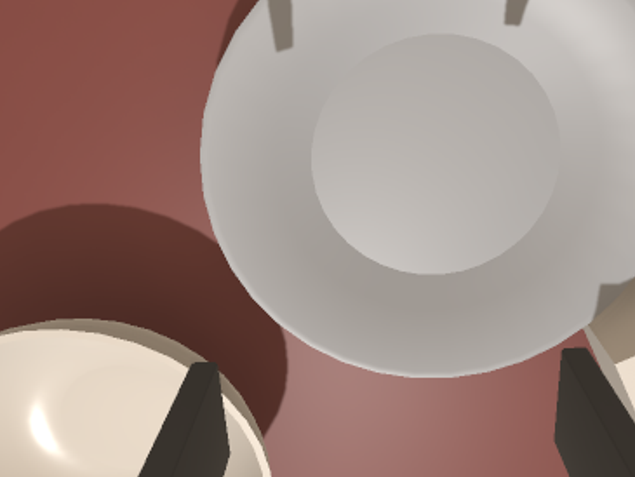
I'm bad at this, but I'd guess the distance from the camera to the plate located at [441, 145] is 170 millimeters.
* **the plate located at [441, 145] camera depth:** 205 millimeters
